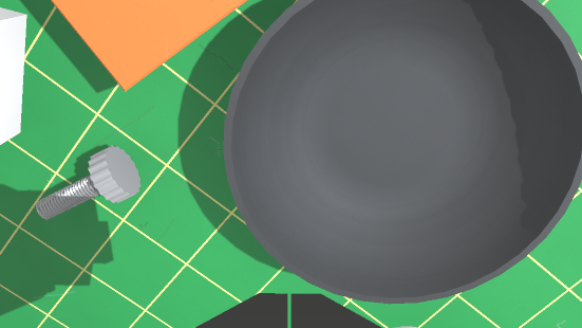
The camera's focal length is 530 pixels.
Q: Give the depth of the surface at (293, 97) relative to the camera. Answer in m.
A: 0.22m
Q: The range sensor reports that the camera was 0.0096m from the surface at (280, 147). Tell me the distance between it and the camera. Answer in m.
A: About 0.225m, going by the photo. Is 0.0096m a typo?
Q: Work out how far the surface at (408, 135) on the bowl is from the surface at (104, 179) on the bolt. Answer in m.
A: 0.132m
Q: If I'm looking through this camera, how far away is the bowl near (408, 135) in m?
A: 0.229m
